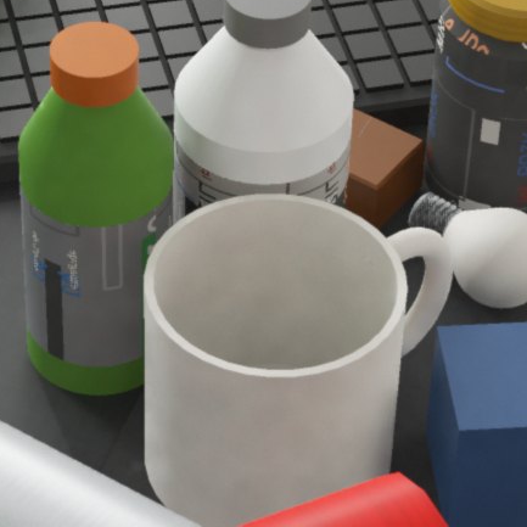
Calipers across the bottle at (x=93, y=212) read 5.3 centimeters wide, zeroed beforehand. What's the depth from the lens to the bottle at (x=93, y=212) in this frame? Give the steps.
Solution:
Actual span = 5.3 cm (as stated)
Opposite edges: (21, 208), (173, 208)
Apparent span = 173 - 21 = 152 px
Focal length: about 2480 px
Depth = focal length * actual span / apparent span = 2480 * 5.3 / 152 = 86.5 cm
